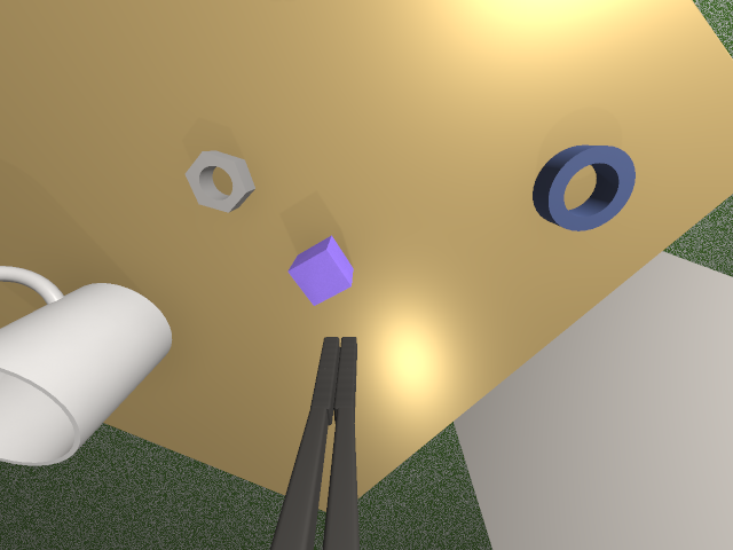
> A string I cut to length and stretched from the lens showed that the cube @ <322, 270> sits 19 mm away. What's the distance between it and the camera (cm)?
19 mm can't be right. It looks like about 18.8 cm.
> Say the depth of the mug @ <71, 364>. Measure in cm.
16.9 cm
